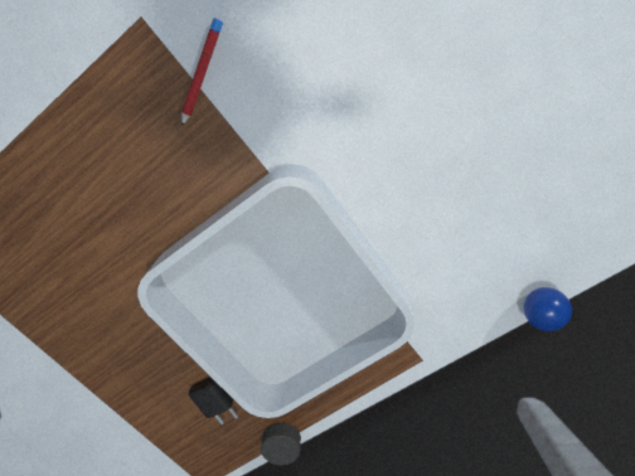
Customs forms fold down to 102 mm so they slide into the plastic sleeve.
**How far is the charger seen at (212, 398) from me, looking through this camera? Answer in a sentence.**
The charger seen at (212, 398) sits 495 mm from the camera.

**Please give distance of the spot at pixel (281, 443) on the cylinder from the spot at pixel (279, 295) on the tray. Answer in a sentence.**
The straight-line distance between the spot at pixel (281, 443) on the cylinder and the spot at pixel (279, 295) on the tray is 183 mm.

